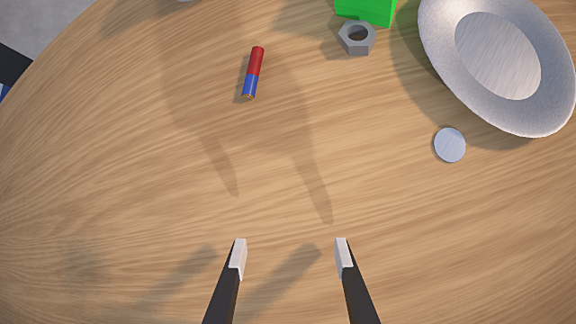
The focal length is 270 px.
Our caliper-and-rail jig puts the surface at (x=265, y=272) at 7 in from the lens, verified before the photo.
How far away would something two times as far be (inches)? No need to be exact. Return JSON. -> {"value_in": 14}
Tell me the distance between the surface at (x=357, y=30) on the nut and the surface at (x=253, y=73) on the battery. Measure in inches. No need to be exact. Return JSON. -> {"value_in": 4}
